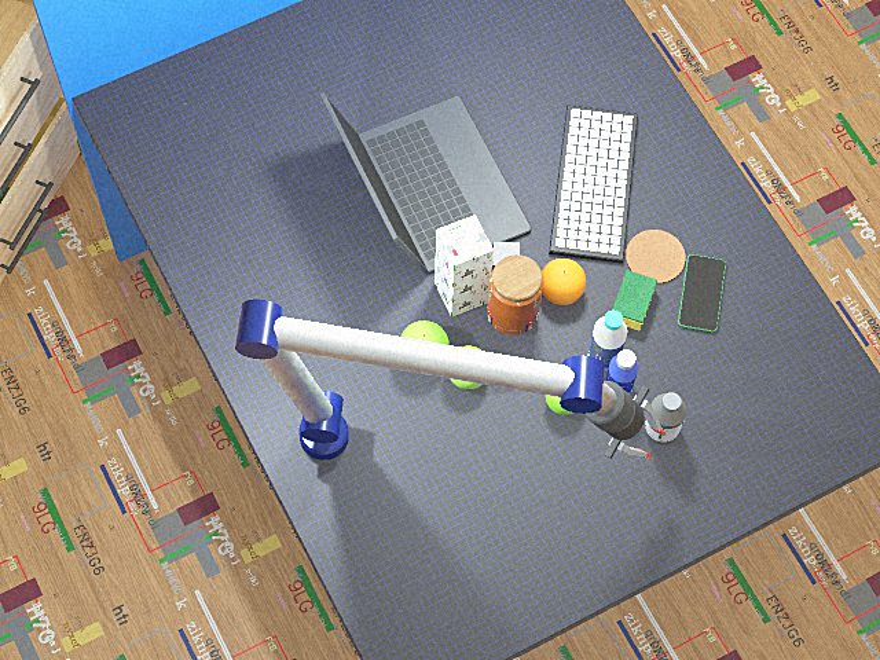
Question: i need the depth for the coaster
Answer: 305 cm, roughly.

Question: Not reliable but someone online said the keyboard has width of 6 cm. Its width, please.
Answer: I'd say 13 cm.

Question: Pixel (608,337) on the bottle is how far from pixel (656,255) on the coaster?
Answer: The distance is about 26 cm.

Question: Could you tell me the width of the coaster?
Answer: About 10 cm across.

